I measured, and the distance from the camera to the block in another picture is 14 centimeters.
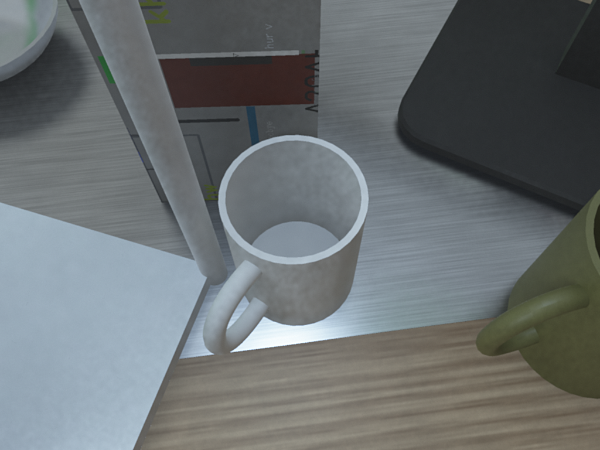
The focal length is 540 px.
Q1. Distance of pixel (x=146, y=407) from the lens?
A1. Approx. 26.3 centimeters

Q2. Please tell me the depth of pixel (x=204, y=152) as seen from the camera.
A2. Approx. 28.5 centimeters

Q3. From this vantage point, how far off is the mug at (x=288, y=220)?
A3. Approx. 31.7 centimeters

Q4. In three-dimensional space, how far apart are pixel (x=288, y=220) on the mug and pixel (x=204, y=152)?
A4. Approx. 6.5 centimeters

